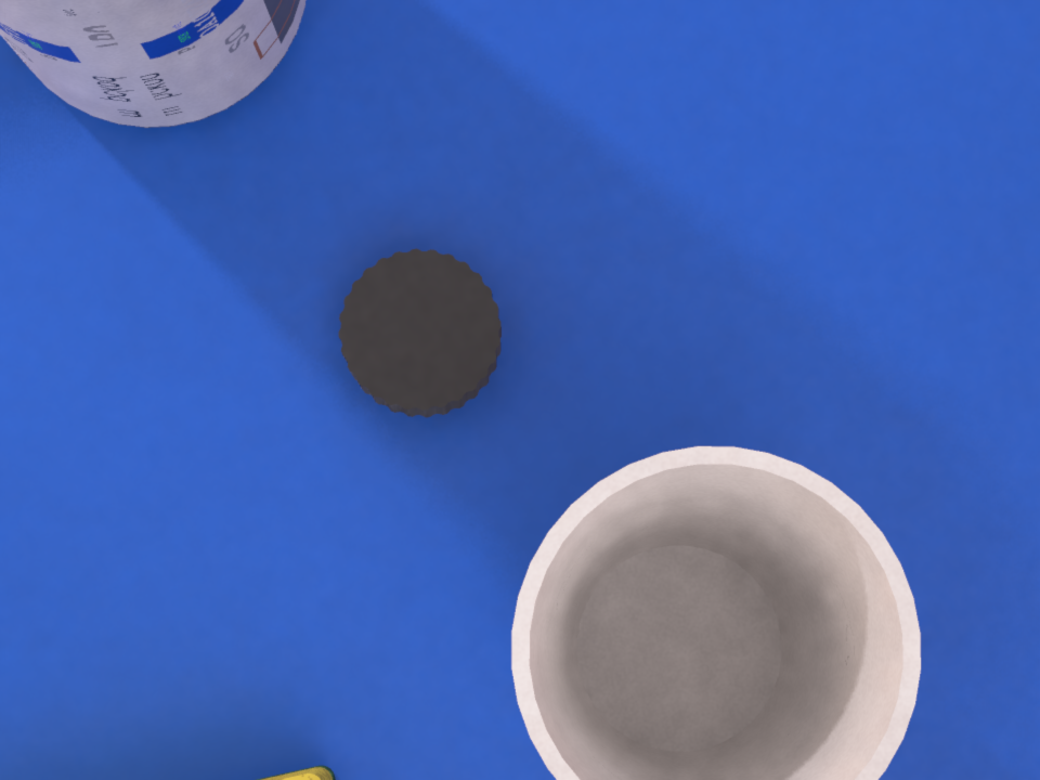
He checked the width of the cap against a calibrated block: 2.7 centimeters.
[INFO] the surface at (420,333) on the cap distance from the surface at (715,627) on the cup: 7 centimeters
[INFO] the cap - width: 2.7 centimeters
